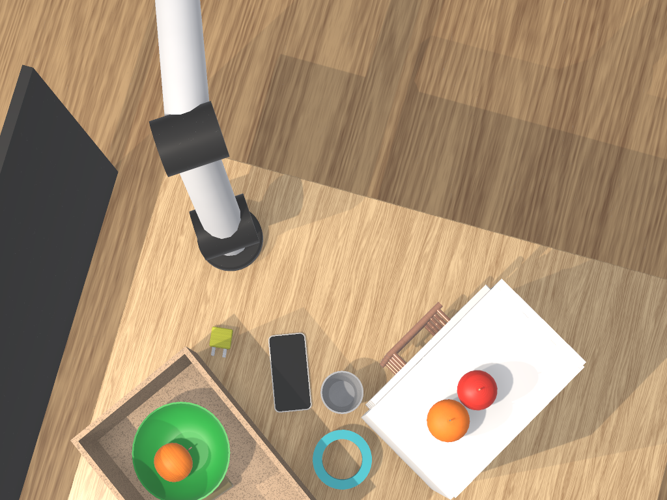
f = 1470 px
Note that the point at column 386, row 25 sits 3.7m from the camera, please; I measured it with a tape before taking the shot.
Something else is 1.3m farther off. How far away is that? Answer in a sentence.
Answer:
That would be 5m.
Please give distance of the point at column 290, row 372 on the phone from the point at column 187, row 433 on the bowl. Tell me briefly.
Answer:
Straight line: 0.23m.
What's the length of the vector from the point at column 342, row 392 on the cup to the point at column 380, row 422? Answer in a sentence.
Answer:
It comes to 0.46m.
